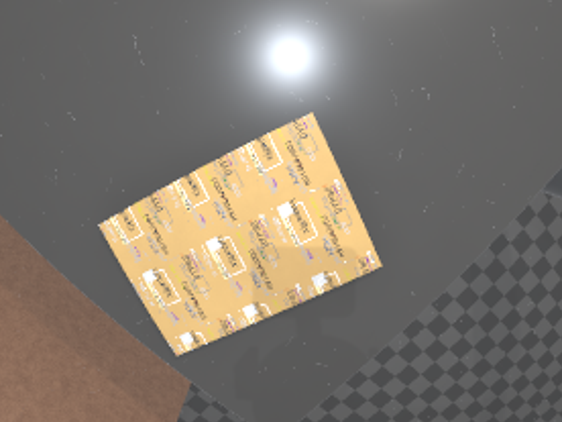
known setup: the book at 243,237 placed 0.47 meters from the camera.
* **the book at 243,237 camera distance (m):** 0.47
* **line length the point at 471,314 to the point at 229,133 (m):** 1.25
